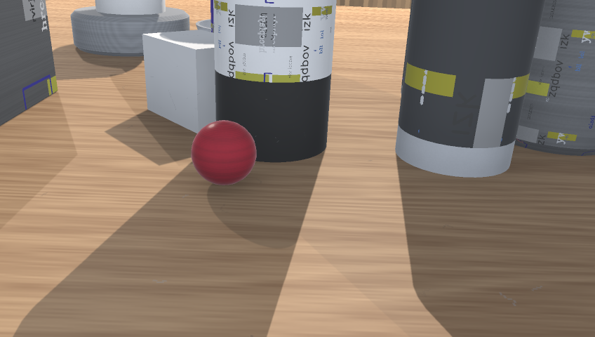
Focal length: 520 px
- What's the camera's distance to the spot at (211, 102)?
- Approximately 29.1 cm.
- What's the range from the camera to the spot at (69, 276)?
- Approximately 16.3 cm.
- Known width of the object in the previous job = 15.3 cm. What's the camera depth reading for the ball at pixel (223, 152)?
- Approximately 21.4 cm.
